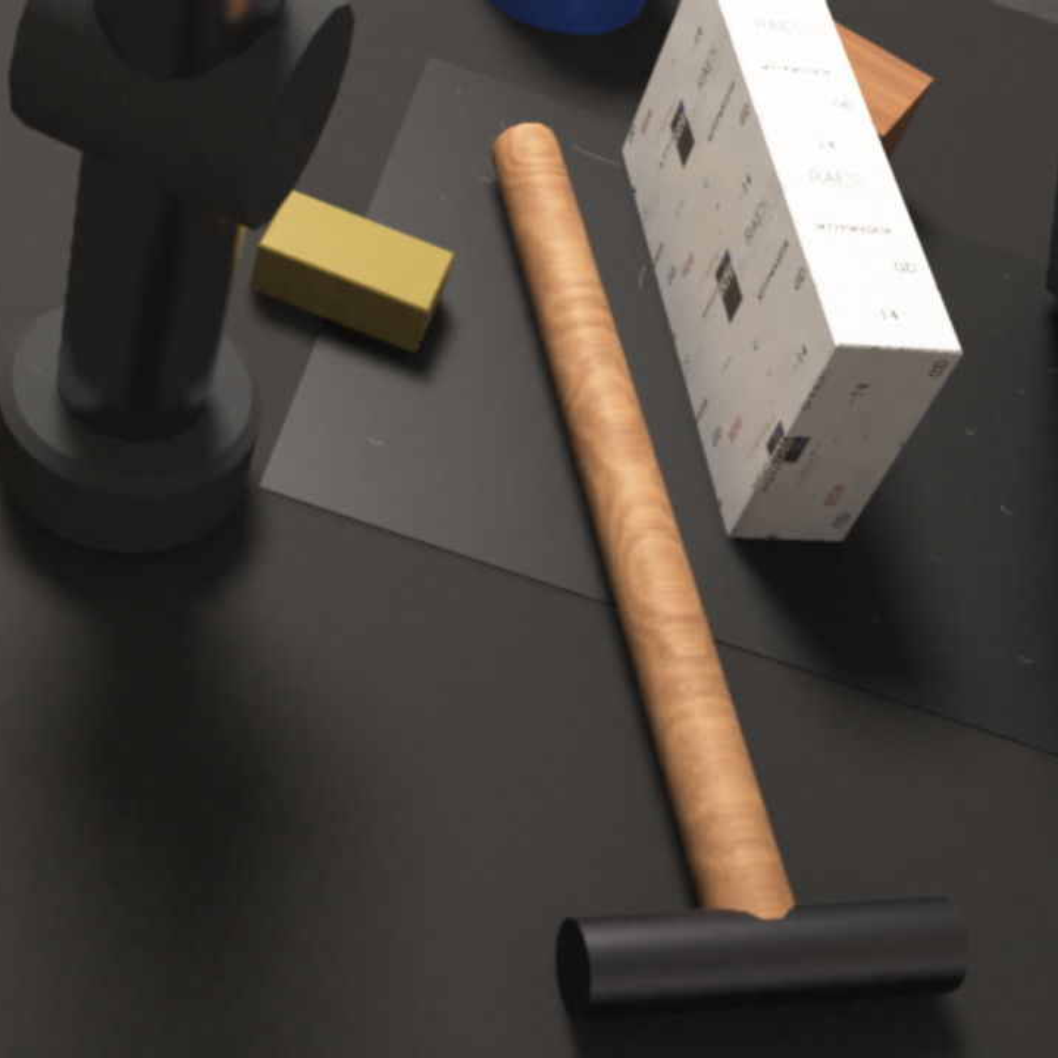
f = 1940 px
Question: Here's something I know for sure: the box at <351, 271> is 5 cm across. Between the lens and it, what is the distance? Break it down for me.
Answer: Actual size: about 5.0 cm (as stated)
Opposite edges: (330, 319), (369, 221)
Size in pixels = sqrt((369 - 330)^2 + (319 - 221)^2) = 105 px
Depth = focal length * actual size / size in pixels = 1940 * 5.0 / 105 = 92.4 cm
